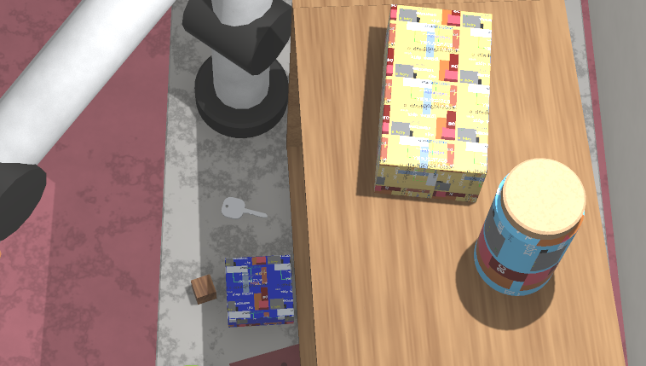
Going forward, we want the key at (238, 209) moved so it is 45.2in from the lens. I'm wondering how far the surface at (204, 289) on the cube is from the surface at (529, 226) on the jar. Around 21.3in.
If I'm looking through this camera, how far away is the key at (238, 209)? Around 61.4in.
